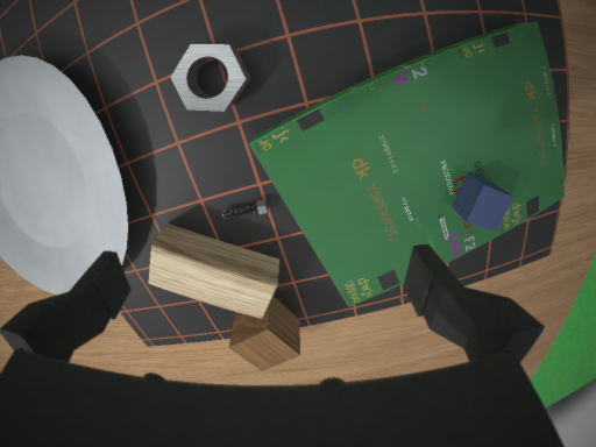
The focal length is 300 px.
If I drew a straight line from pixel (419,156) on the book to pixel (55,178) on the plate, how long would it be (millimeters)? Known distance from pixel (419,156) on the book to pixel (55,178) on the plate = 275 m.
Roughly 275 millimetres. The 275 m figure must have the wrong number or unit.

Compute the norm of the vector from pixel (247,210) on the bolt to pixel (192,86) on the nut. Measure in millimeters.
I'd say 89 millimetres.

